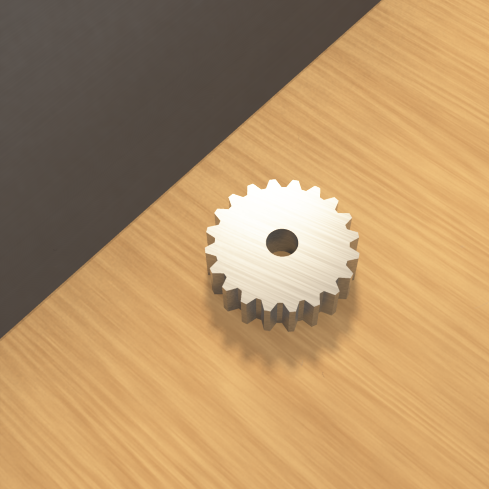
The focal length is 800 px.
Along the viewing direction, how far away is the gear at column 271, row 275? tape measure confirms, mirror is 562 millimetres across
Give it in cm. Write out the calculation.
Actual size: about 5.4 cm
Opposite edges: (205, 253), (358, 257)
Size in the image = sqrt((358 - 205)^2 + (257 - 253)^2) = 153 px
Distance = focal length * actual size / size in the image = 800 * 5.4 / 153 = 28.2 cm
